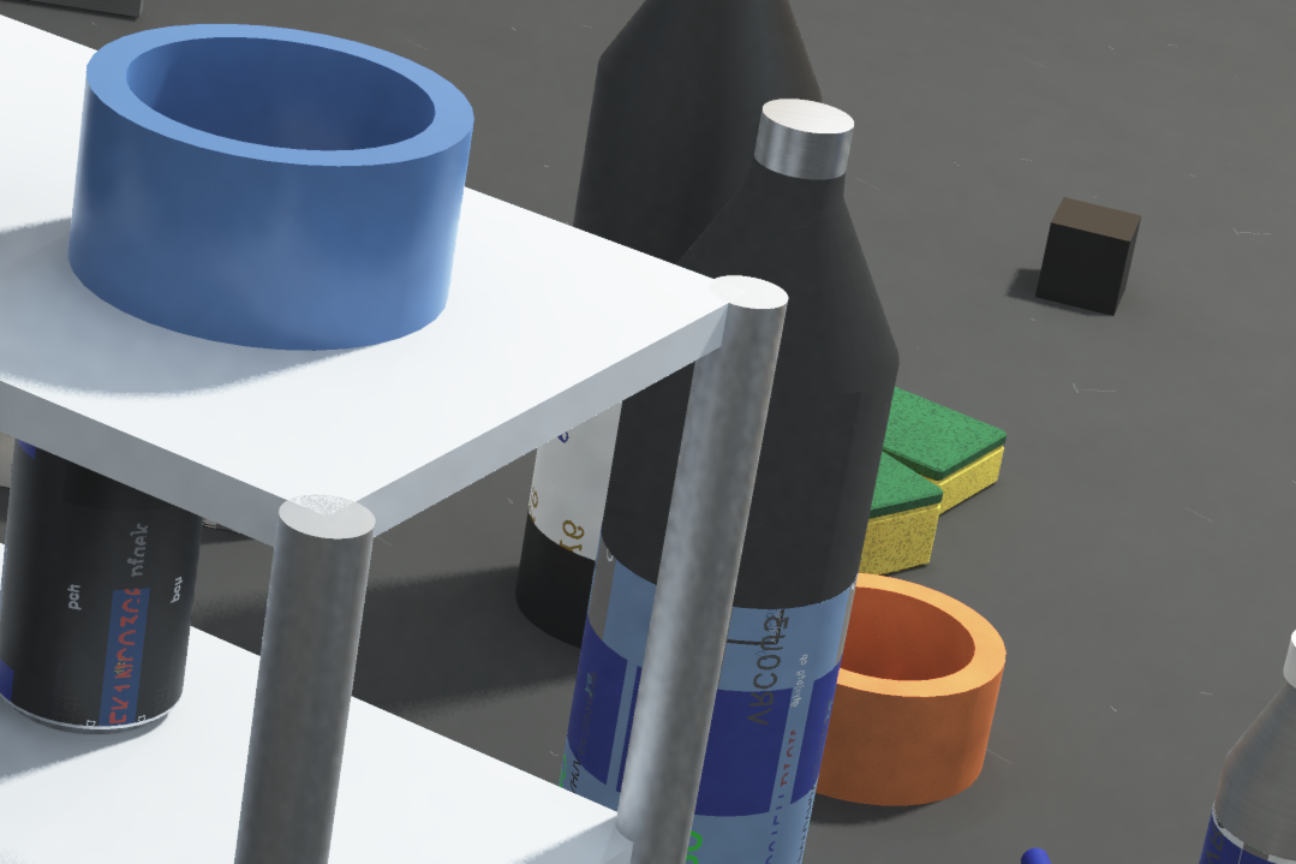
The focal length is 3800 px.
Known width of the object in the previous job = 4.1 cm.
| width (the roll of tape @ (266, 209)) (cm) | 9.3 |
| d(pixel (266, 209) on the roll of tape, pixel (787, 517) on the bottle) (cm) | 36.5 |
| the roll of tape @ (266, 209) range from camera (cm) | 89.7 |
